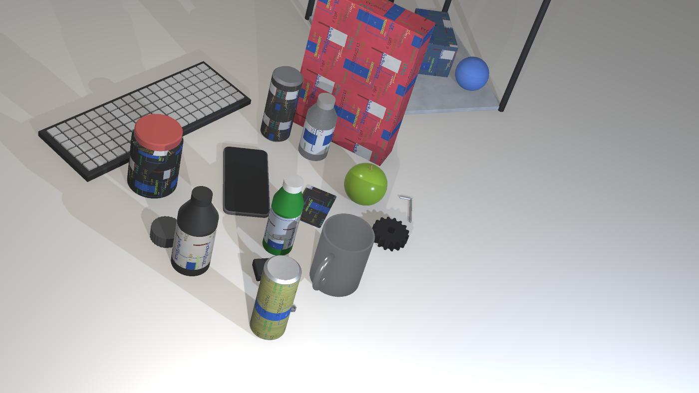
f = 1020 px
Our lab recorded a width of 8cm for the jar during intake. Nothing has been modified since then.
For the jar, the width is 8cm.
